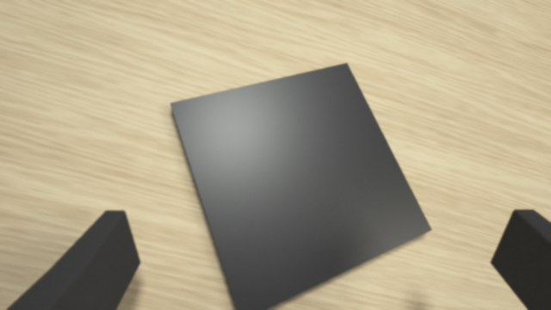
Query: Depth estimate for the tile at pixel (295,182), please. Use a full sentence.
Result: The tile at pixel (295,182) is at a depth of 11.7 centimetres.
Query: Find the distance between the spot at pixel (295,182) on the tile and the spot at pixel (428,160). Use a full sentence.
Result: The straight-line distance between the spot at pixel (295,182) on the tile and the spot at pixel (428,160) is 6.7 centimetres.
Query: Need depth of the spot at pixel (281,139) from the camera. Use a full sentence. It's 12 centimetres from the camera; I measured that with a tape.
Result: The camera sees the spot at pixel (281,139) at a depth of 12 centimetres.
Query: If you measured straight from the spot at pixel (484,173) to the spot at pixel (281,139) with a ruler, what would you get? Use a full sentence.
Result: As the crow flies, the spot at pixel (484,173) to the spot at pixel (281,139) is 9.8 centimetres.
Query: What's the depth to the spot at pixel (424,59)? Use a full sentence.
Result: The spot at pixel (424,59) sits 15.8 centimetres from the camera.
